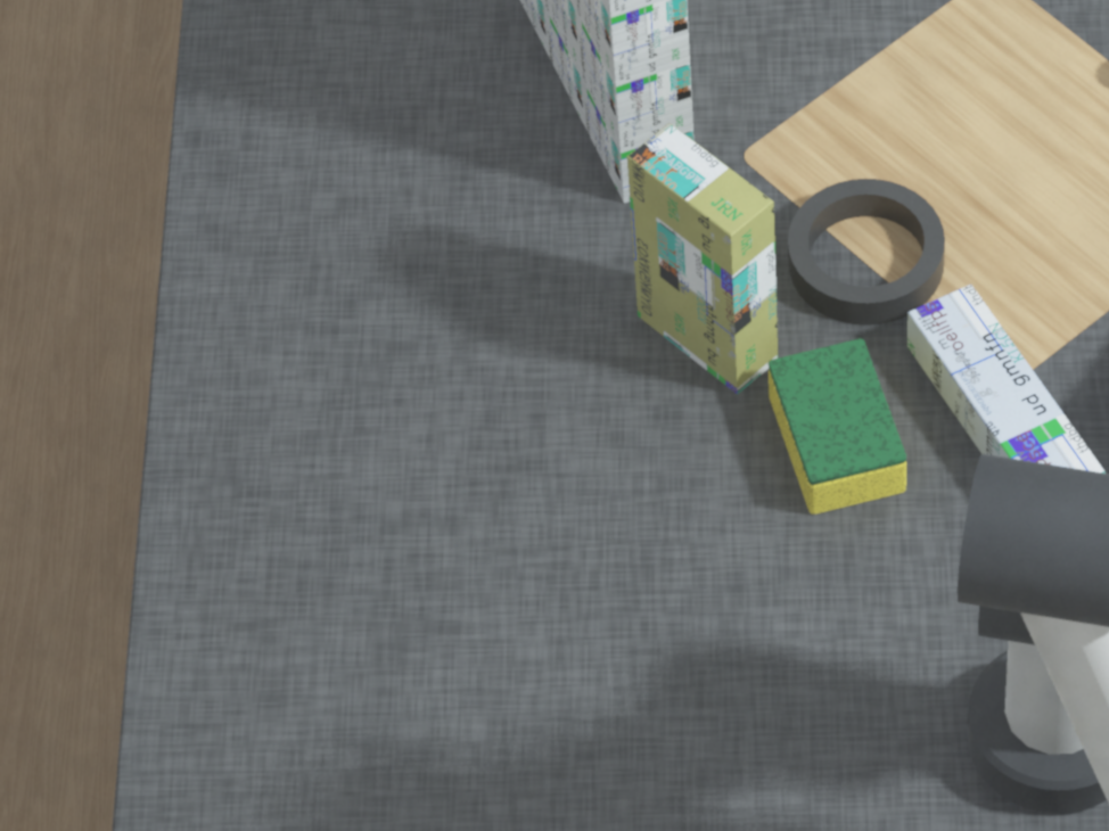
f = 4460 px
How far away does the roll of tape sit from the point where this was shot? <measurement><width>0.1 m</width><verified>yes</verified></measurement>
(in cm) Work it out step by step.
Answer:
Physical size: about 10.0 cm (as stated)
Opposite edges: (788, 252), (944, 252)
Size in the image = 944 - 788 = 156 px
Distance from the camera = focal length * physical size / size in the image = 4460 * 10.0 / 156 = 285.9 cm
